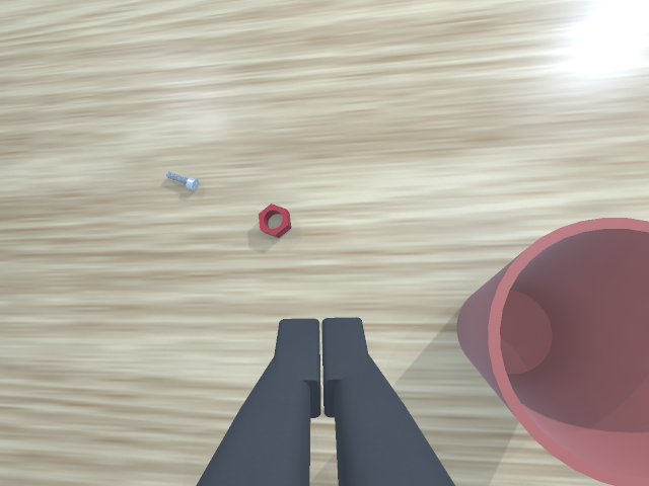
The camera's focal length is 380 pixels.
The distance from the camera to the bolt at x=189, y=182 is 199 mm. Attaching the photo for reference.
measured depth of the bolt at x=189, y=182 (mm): 199
